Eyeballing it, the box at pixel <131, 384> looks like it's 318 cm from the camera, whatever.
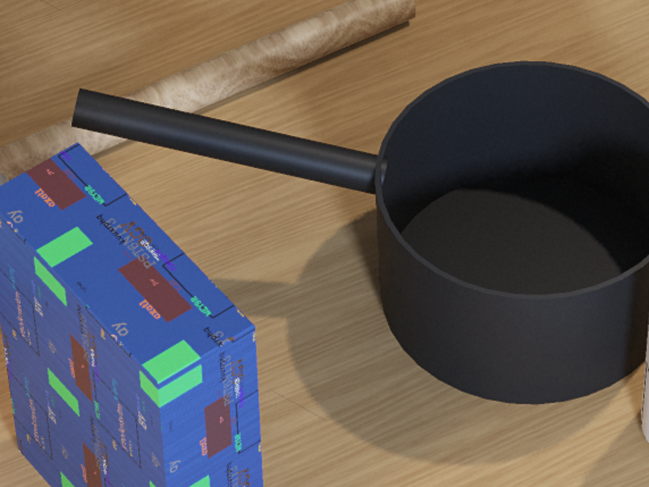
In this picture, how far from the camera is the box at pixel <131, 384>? 175 cm
